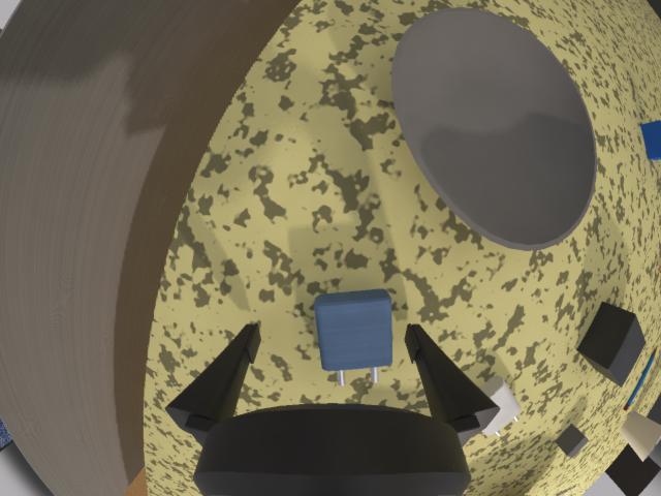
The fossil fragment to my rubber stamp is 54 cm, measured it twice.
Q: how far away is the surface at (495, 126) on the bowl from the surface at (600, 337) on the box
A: About 19 cm.
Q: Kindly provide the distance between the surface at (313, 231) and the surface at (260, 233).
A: About 2.9 cm.
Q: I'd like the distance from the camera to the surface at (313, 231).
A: About 13.3 cm.
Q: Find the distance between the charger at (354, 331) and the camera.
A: About 12 cm.
